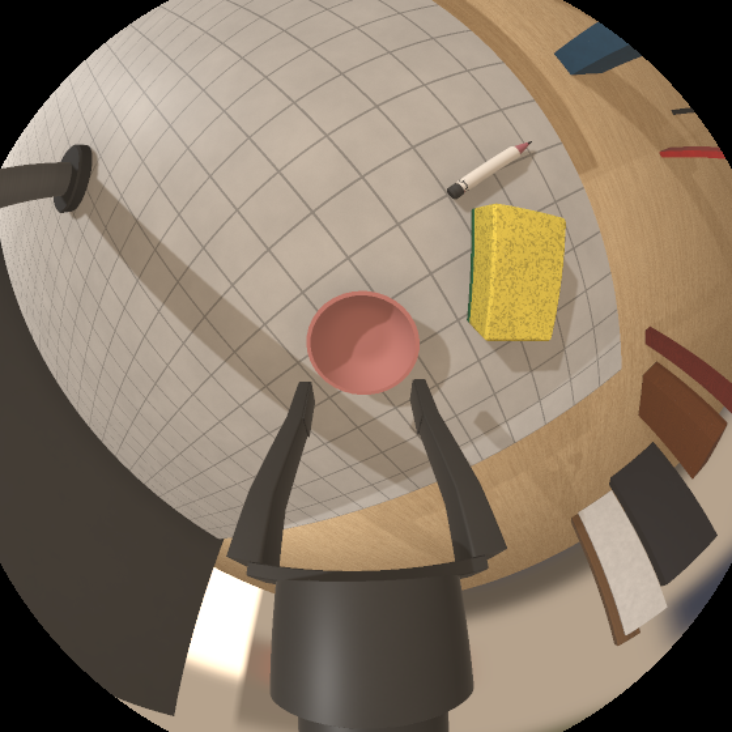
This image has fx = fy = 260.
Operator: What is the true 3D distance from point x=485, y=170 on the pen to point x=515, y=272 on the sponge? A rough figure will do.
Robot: ~8 cm
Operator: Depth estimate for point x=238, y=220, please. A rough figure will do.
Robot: ~16 cm
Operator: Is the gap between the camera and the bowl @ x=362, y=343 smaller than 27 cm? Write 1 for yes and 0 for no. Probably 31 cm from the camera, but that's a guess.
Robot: 1
